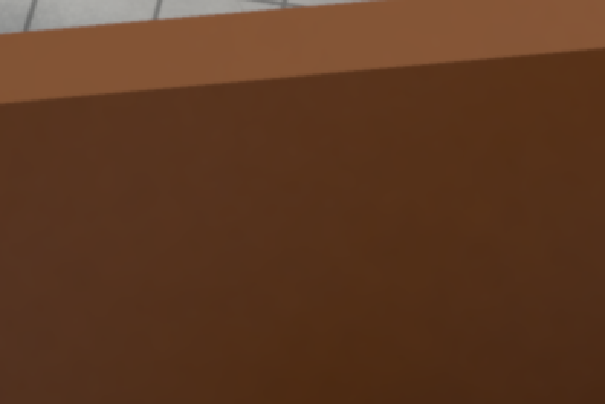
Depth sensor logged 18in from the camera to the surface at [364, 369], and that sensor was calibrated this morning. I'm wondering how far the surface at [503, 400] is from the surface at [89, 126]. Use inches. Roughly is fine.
It comes to 3in.

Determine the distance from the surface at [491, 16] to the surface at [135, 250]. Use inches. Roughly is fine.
Straight line: 2in.

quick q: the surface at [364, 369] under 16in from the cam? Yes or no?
no

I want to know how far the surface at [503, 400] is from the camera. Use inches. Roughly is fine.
The camera is 18in from the surface at [503, 400].

